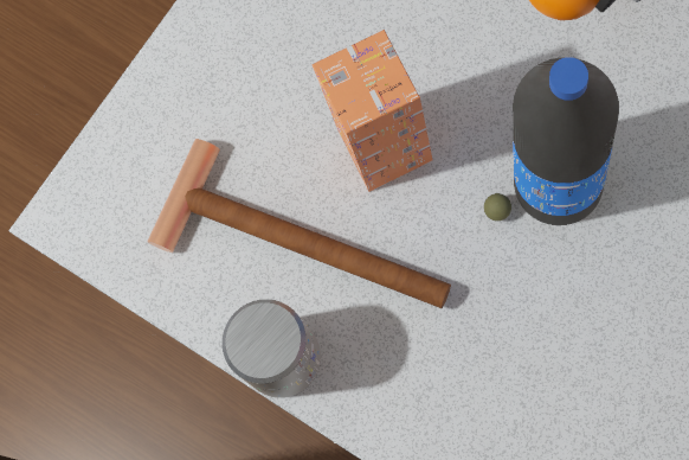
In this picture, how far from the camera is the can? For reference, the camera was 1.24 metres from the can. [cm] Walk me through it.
Distance = 124.0 cm (your figure)
There's nothing to calculate: the depth is 124.0 cm.
